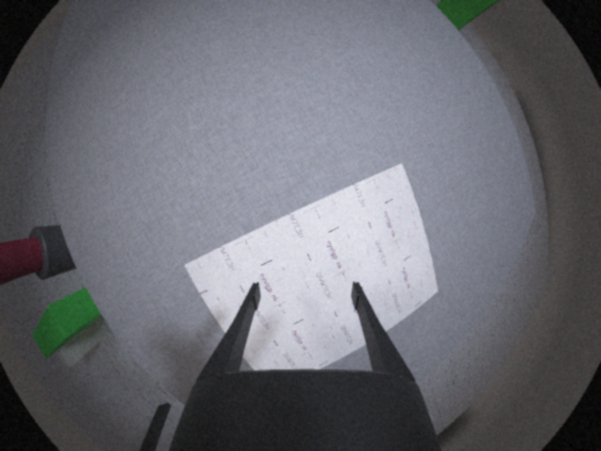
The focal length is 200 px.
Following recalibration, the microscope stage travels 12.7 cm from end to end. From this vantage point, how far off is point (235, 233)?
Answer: 21 cm
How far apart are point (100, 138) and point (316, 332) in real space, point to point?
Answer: 39.2 cm
